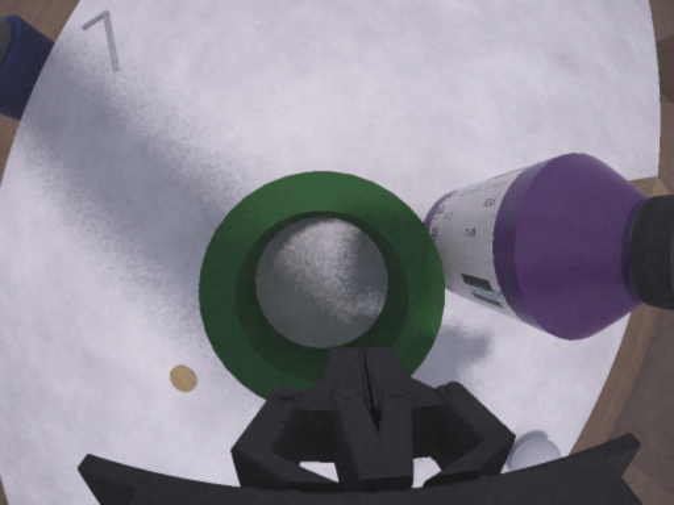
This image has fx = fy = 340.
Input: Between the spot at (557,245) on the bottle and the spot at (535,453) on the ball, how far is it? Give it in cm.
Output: 18.7
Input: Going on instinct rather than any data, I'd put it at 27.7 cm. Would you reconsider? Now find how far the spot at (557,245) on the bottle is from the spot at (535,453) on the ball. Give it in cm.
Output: 18.7
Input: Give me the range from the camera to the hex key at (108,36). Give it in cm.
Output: 17.2
